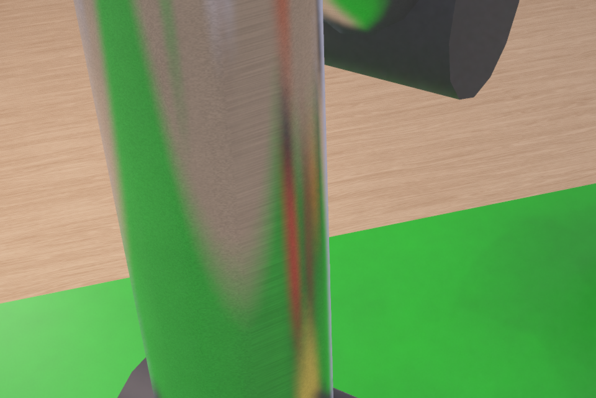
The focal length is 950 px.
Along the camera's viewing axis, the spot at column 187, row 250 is 32.7cm out.
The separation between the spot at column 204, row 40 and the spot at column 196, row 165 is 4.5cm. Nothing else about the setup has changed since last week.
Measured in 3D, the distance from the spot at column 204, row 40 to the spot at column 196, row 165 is 4.5cm.
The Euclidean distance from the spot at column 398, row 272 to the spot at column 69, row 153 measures 141.9cm.
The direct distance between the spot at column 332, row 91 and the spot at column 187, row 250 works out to 189.1cm.
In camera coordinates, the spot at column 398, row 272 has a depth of 73.3cm.
